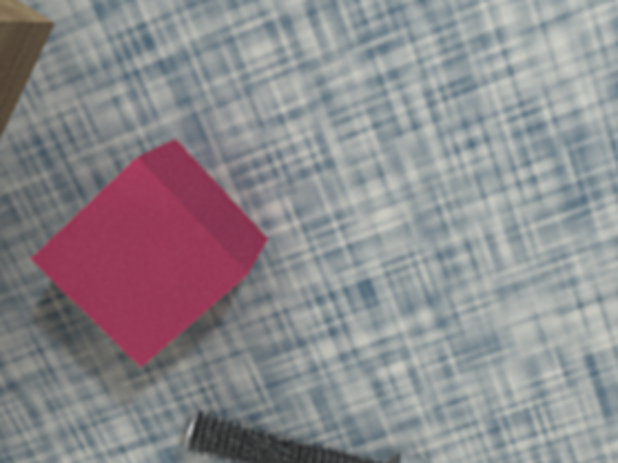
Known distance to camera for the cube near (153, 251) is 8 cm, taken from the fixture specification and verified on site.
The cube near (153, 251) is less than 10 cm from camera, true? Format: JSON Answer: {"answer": true}
